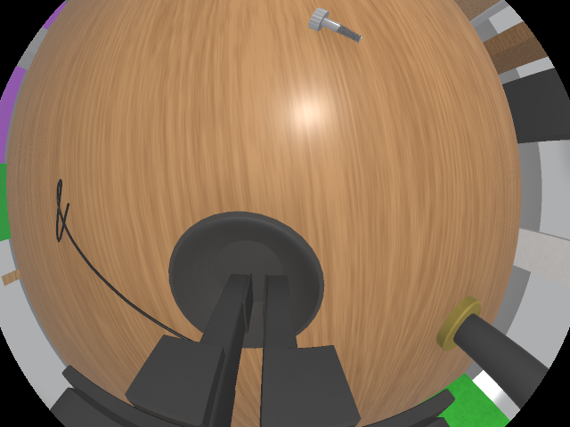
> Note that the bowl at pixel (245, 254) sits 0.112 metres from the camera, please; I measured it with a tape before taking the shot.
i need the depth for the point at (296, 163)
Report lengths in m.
0.11 metres
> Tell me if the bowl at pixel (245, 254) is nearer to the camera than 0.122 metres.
yep
